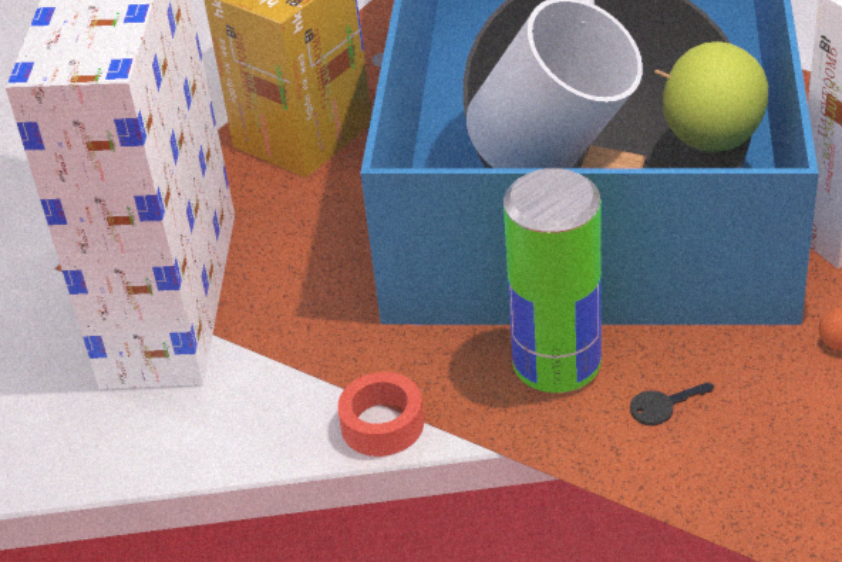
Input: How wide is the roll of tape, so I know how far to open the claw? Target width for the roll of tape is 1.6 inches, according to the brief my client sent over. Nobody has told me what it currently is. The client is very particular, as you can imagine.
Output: approximately 1.8 inches
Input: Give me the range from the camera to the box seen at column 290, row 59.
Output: approximately 39.7 inches
